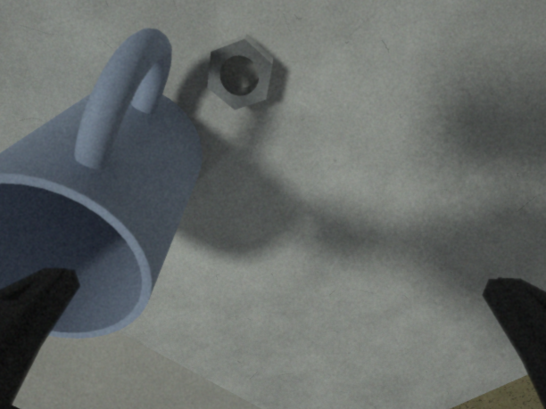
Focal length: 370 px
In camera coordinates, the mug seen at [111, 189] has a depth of 11 cm.
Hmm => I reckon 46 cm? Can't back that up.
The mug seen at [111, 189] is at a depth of 11 cm.
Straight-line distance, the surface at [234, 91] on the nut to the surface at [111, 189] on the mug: 7.9 cm.
